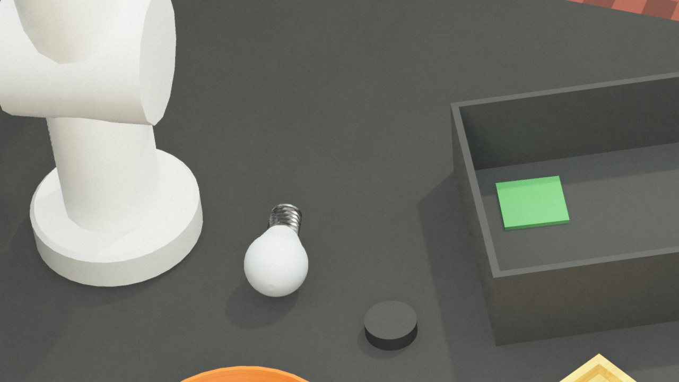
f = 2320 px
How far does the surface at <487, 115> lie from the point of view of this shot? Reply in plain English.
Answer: It's roughly 1.87 m from the lens.
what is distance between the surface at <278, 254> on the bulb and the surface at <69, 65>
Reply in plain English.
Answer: I'd say 0.22 m.
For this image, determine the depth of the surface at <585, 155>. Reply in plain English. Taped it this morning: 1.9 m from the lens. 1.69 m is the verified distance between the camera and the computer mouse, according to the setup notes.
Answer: It's 1.9 m away.
